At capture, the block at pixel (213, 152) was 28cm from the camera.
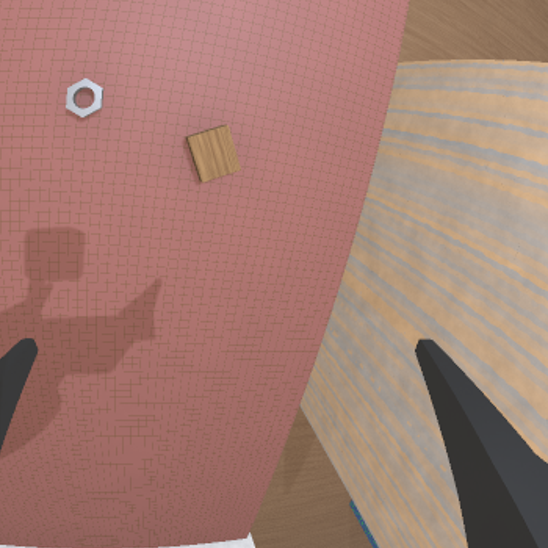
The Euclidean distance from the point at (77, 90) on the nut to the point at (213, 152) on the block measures 11.4cm.
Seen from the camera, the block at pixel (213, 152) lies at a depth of 28cm.
